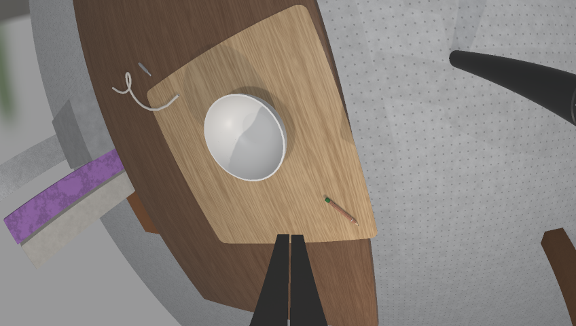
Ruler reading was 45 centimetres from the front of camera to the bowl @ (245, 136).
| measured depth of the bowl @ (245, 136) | 45 centimetres |
